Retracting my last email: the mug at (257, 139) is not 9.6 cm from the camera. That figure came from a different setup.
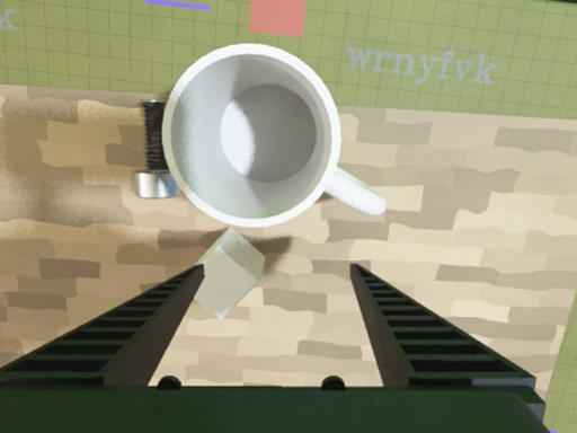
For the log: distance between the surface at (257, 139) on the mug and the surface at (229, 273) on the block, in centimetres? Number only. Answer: 8.4
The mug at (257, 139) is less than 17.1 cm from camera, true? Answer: no
